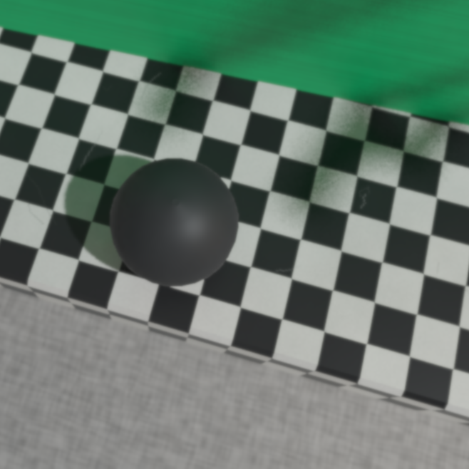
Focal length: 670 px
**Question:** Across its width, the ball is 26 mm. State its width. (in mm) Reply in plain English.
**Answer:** 26 mm wide.

